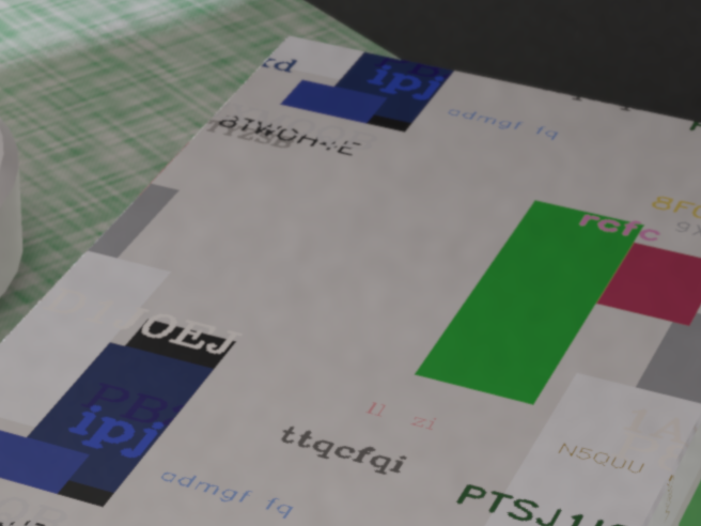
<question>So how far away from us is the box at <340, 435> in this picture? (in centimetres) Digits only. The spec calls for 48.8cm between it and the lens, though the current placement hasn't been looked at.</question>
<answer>57.1</answer>
